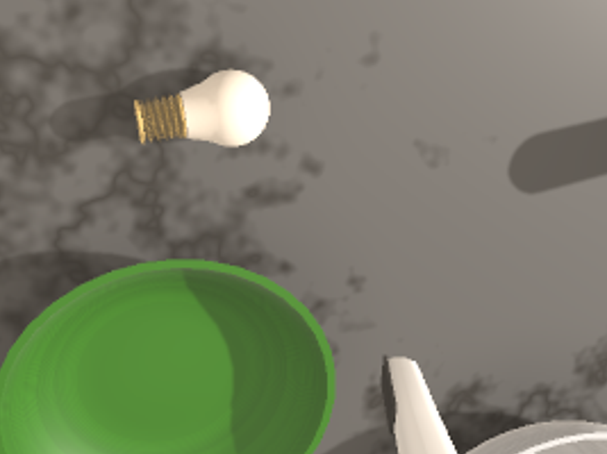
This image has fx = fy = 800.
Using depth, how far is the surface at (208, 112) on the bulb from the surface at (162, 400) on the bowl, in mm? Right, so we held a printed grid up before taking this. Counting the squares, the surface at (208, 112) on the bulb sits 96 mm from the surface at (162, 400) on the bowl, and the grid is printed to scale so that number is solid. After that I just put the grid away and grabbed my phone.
96 mm
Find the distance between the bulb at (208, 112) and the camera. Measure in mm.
~192 mm
